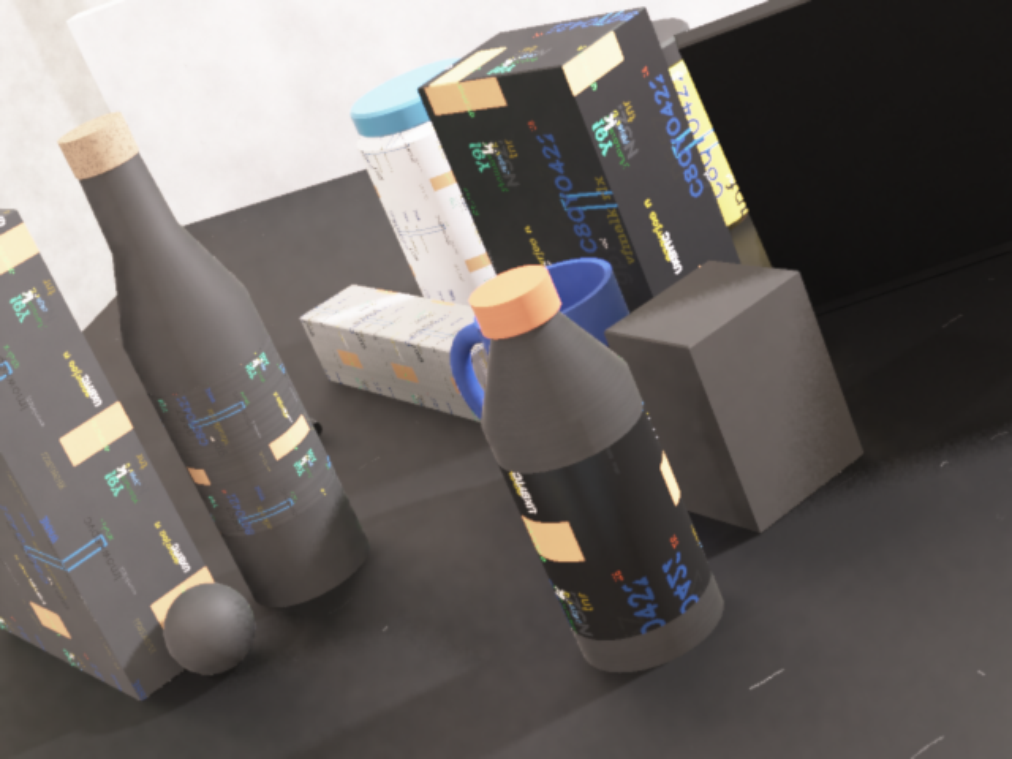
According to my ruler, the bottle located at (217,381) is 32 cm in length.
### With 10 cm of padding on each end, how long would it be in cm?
52

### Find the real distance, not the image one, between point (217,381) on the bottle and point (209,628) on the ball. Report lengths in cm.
14.5

